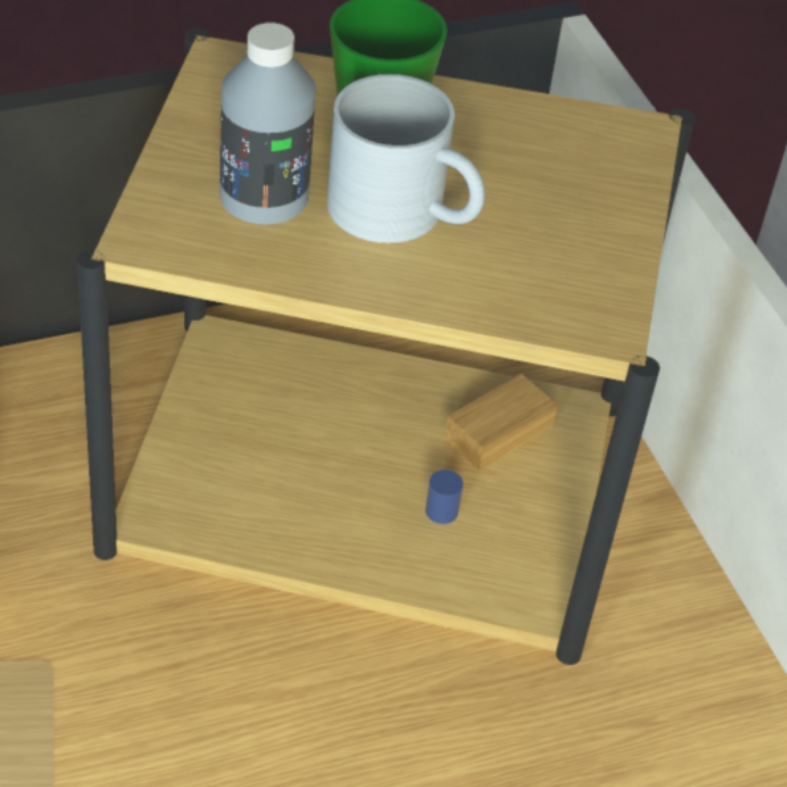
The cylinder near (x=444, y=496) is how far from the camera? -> 56.3 inches.
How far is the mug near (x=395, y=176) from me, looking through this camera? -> 47.1 inches.
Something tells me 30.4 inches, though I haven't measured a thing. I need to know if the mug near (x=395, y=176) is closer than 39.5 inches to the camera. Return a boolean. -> False
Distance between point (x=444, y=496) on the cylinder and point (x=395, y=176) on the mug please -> 13 inches.
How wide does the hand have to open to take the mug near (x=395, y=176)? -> 3.6 inches.
